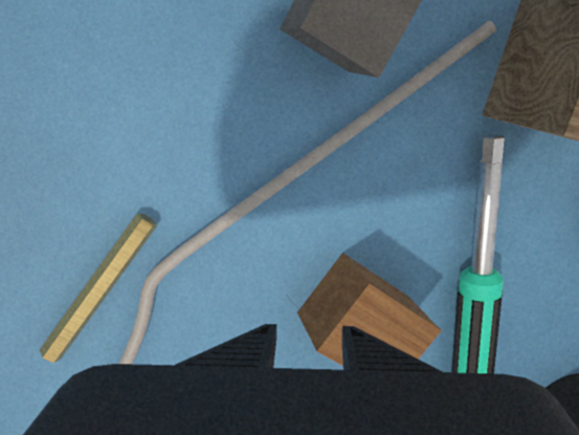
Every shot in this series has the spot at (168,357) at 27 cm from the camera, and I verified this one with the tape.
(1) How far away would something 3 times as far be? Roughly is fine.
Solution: 81 cm
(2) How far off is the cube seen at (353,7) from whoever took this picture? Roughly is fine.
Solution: 20 cm
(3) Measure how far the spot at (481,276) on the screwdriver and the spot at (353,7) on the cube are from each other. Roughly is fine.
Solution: 16 cm
